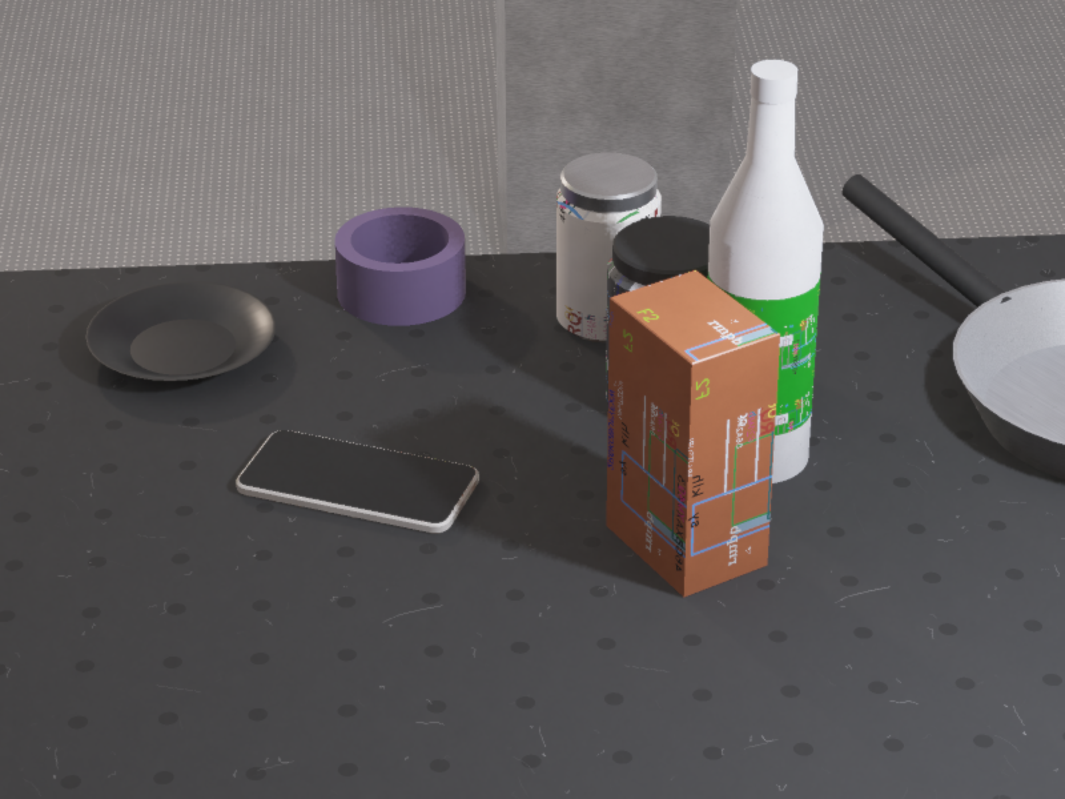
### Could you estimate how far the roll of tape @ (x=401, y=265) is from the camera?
2.02 m.

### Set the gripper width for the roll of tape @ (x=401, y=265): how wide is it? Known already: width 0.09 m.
0.09 m.

